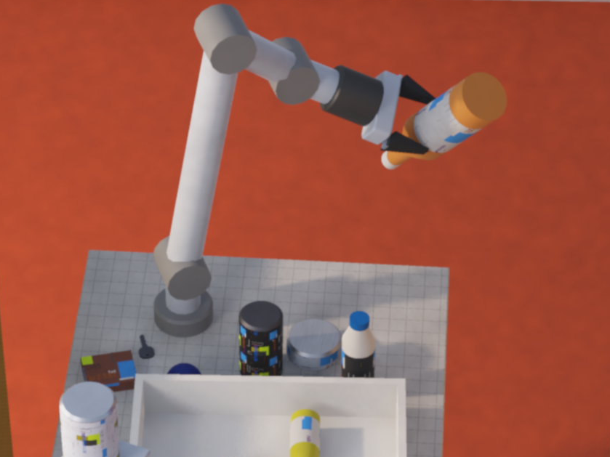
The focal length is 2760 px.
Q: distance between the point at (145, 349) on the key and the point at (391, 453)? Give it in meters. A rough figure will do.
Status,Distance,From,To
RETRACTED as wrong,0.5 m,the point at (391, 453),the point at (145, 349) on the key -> 0.4 m
